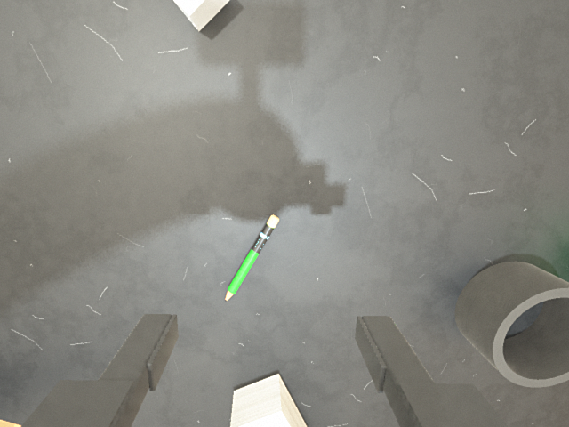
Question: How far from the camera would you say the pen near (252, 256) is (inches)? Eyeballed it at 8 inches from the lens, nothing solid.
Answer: 10

